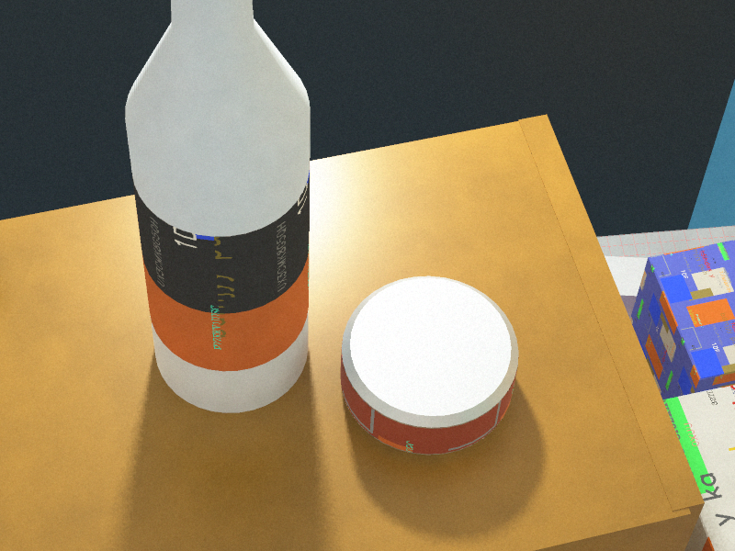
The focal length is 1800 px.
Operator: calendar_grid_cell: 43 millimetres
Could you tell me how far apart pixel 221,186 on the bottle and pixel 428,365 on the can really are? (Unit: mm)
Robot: I get 176 millimetres.
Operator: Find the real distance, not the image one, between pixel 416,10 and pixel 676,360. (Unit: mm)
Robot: 547 millimetres
